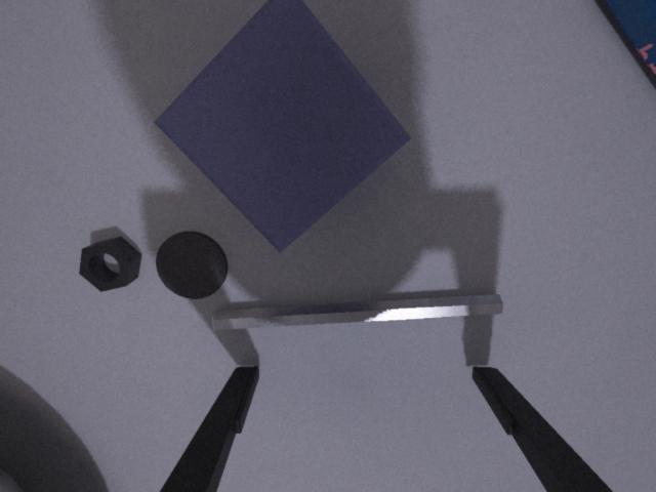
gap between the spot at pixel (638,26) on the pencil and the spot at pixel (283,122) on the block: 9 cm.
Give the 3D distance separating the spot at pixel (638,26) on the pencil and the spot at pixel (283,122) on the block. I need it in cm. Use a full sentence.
As the crow flies, the spot at pixel (638,26) on the pencil to the spot at pixel (283,122) on the block is 9 cm.
